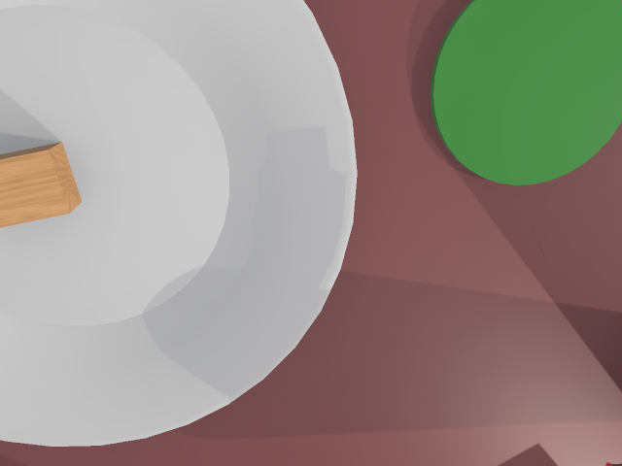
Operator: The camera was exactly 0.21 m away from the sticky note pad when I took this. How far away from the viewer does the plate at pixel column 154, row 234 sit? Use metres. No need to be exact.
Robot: 0.23 m
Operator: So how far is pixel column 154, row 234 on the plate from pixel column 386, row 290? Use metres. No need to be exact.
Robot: 0.11 m
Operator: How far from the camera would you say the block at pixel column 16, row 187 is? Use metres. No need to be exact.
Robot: 0.2 m
